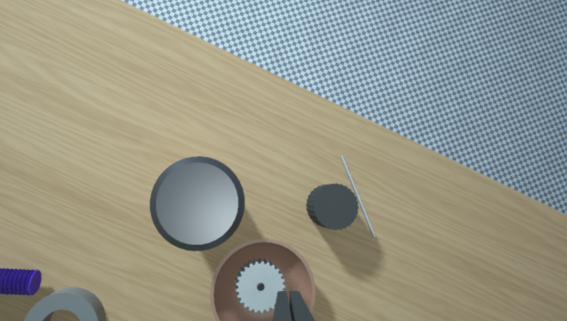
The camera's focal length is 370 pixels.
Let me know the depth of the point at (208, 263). 329 millimeters
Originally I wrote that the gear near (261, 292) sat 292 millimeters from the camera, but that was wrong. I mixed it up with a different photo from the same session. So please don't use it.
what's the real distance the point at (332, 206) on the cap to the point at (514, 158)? 1424 millimeters
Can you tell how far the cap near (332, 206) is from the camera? 323 millimeters
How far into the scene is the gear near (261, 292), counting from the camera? 310 millimeters
